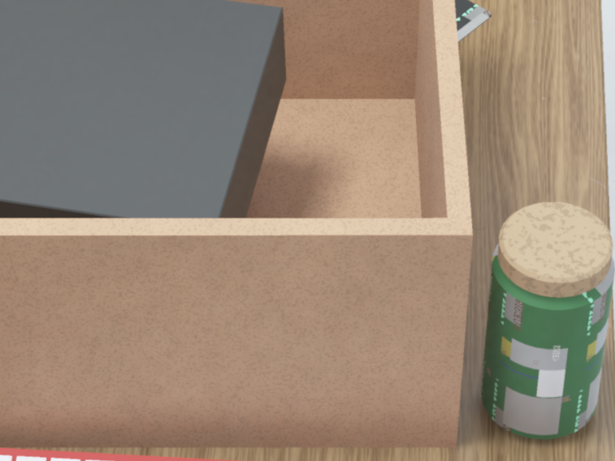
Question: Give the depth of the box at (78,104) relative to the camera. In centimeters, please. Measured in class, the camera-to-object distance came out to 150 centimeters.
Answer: You said it's 150 centimeters.

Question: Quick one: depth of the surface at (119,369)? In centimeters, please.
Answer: 145 centimeters from the camera.

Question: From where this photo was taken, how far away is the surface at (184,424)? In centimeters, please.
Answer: The depth is 149 centimeters.

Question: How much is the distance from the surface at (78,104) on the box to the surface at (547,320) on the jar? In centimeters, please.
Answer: 31 centimeters

